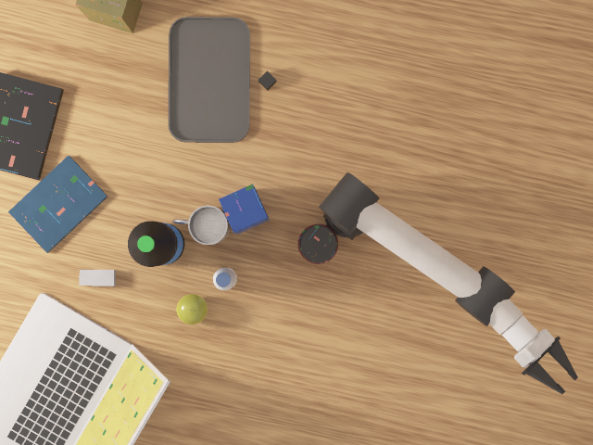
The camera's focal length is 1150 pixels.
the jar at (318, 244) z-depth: 229 centimetres.
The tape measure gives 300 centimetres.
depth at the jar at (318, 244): 300 centimetres.
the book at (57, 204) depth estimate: 317 centimetres.
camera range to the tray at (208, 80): 319 centimetres.
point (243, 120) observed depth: 319 centimetres.
